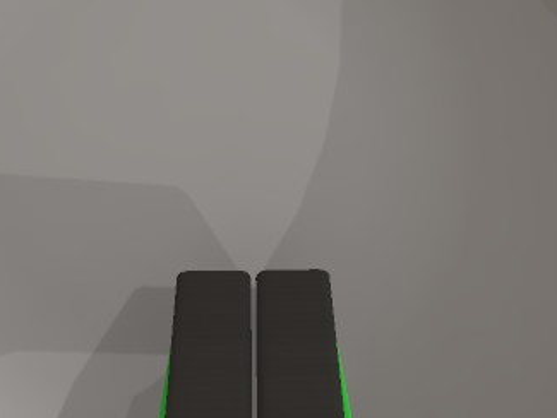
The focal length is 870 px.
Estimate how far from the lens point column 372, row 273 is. About 13.3 cm
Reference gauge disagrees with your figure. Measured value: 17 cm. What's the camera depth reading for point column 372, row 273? 17 cm
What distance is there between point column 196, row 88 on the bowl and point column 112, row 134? About 1.7 cm
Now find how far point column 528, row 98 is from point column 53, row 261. About 9.1 cm
